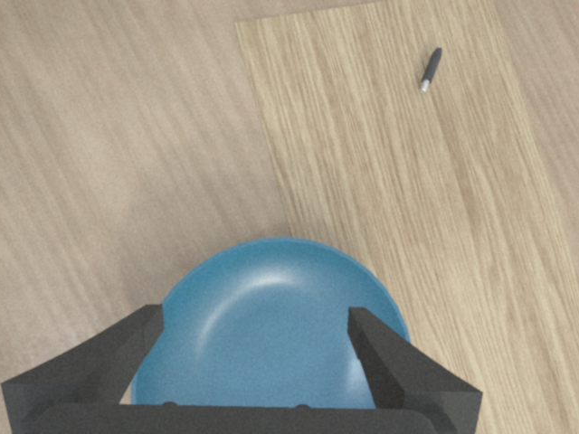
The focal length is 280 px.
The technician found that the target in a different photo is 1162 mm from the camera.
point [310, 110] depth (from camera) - 245 mm
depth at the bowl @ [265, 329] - 218 mm
